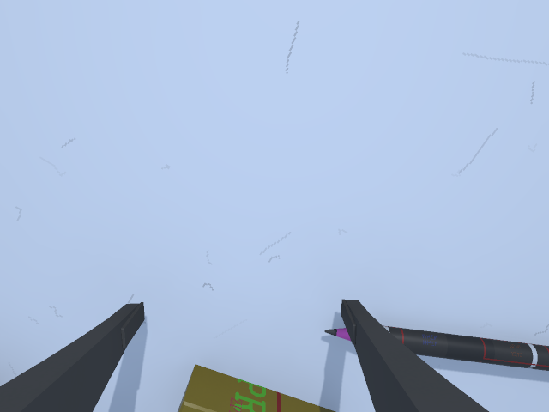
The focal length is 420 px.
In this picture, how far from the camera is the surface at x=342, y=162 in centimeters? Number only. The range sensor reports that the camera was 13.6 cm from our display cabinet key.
14.9
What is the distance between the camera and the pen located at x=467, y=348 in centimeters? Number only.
15.3
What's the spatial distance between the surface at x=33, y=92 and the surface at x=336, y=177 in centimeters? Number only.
10.8
